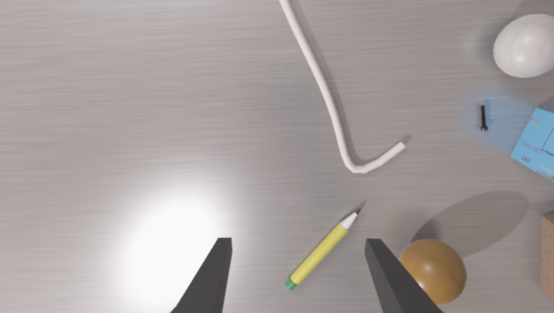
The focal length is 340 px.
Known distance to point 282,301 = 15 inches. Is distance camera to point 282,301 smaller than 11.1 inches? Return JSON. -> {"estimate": false}
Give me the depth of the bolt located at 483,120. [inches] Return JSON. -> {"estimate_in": 11.5}
